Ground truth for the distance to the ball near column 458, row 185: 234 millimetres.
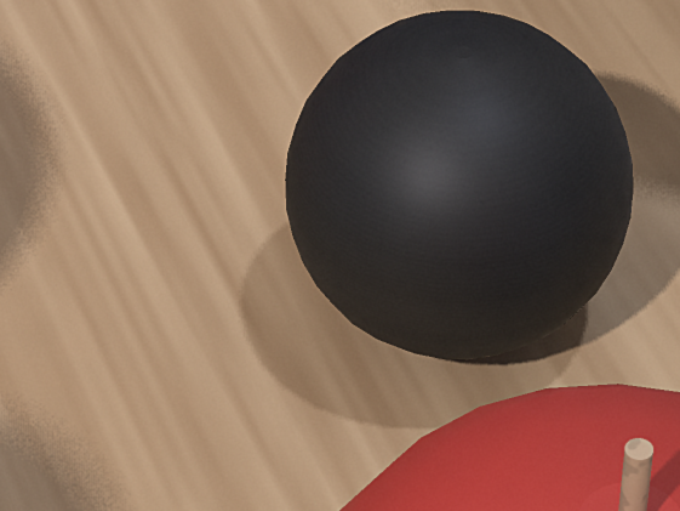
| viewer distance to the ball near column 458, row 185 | 234 millimetres |
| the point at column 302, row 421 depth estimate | 251 millimetres |
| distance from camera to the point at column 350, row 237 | 239 millimetres |
